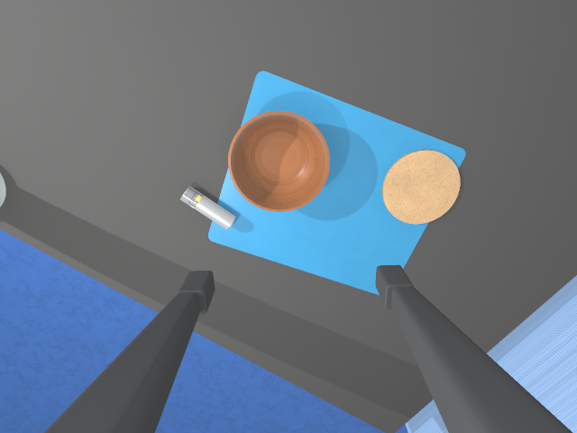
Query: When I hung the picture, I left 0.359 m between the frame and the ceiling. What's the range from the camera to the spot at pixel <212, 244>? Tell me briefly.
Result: Around 0.462 m.
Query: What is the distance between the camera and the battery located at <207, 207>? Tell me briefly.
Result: It's about 0.42 m away.
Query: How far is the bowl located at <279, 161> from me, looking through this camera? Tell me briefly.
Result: About 0.415 m.
